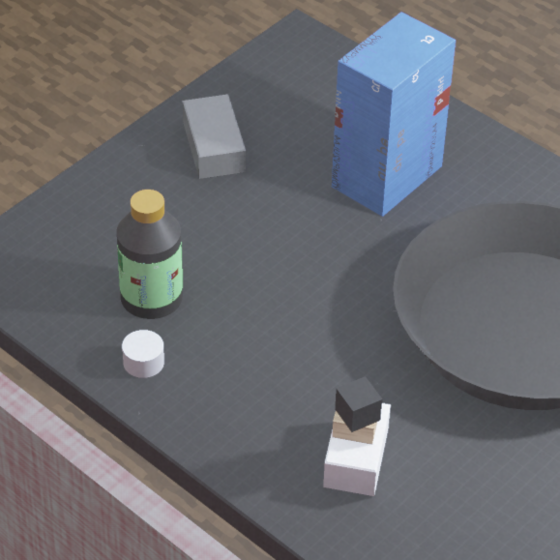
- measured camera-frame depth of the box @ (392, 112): 1.74m
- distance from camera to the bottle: 1.7m
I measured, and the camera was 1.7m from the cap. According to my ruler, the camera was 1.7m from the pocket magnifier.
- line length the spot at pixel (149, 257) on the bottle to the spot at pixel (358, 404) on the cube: 0.25m
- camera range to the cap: 1.7m
